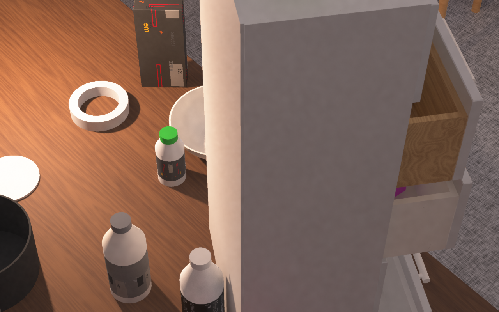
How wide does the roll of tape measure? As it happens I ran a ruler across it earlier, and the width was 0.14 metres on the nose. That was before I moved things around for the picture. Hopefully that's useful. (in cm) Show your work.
True span ≈ 14.0 cm (given)
There's nothing to calculate: the width is 14.0 cm.
